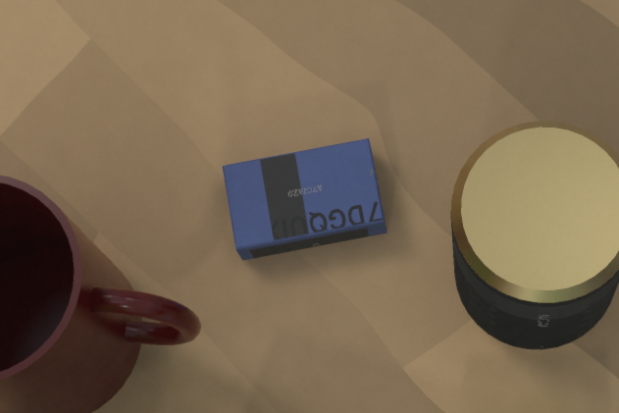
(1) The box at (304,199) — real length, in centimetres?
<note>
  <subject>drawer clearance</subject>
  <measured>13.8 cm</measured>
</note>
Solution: 6.7 cm.
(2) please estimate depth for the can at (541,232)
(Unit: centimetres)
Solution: 61 cm.
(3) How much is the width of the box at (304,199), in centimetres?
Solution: 4.4 cm.
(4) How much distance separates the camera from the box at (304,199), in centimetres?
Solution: 70.5 cm.
